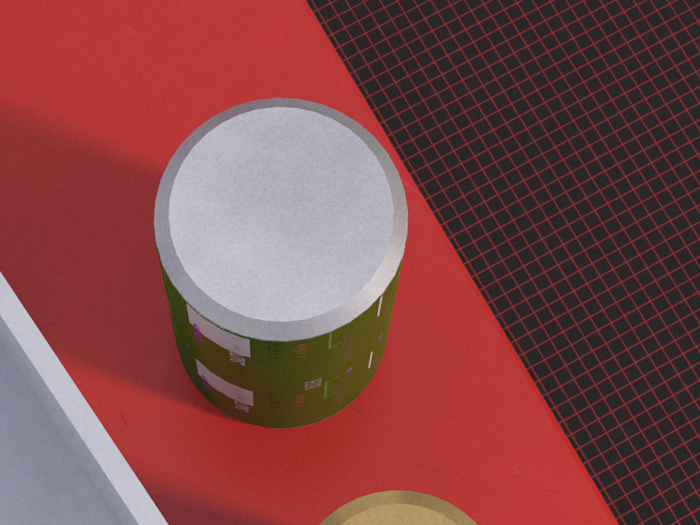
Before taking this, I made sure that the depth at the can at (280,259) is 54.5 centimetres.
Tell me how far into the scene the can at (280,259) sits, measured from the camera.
54.5 centimetres
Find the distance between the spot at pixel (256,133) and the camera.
55.4 centimetres
